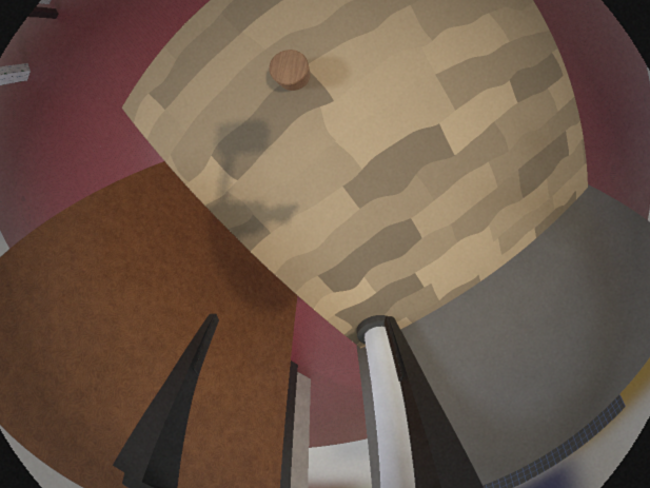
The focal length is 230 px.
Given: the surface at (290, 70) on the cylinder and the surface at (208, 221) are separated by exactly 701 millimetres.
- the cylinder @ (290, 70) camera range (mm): 225
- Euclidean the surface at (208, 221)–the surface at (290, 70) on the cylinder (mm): 701
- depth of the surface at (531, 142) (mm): 305
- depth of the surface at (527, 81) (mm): 242
